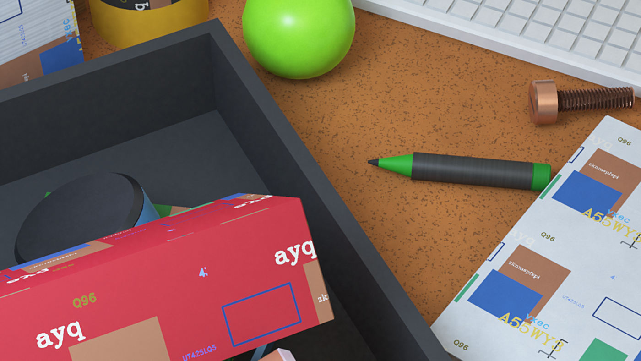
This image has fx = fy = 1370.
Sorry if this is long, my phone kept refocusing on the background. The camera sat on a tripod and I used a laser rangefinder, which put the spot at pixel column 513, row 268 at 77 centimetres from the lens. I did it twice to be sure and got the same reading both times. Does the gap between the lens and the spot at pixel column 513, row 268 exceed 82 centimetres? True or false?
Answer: false
